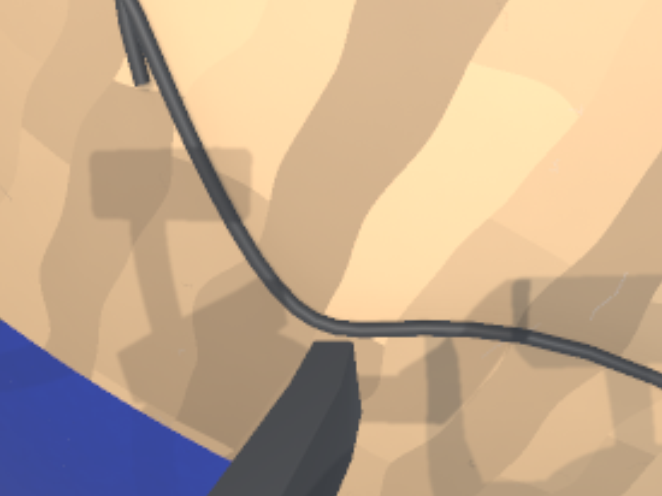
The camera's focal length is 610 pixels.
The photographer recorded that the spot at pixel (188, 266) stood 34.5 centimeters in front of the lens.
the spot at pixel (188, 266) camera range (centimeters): 34.5
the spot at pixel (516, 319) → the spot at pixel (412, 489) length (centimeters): 15.8
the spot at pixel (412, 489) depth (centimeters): 39.7
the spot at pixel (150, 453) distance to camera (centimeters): 224.3
